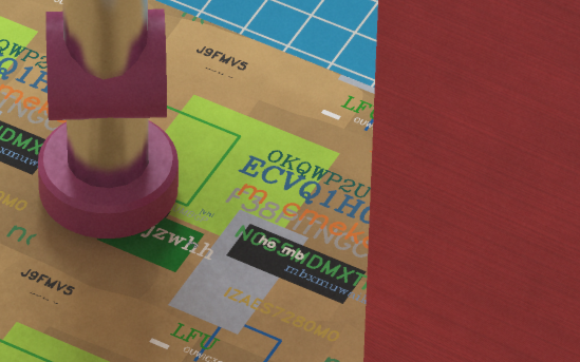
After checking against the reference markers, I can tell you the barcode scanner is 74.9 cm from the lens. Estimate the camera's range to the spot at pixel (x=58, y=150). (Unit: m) 3.44
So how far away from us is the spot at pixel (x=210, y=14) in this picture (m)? 4.91
